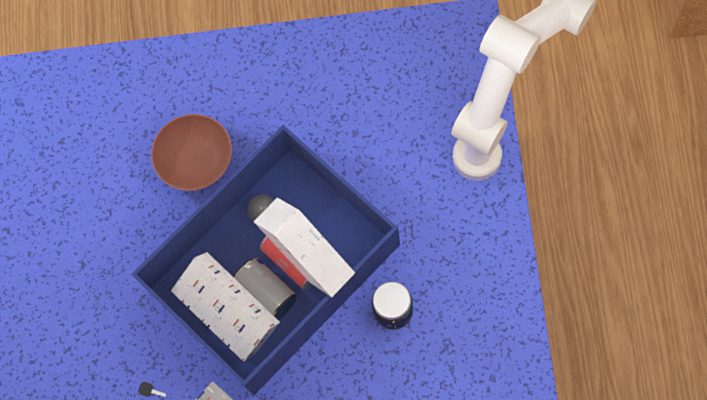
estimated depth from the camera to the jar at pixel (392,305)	2.21 metres
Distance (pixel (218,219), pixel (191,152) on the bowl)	0.16 metres
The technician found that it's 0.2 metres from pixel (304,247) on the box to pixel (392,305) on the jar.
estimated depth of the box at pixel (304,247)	2.09 metres
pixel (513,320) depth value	2.23 metres
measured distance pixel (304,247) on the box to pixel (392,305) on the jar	0.2 metres
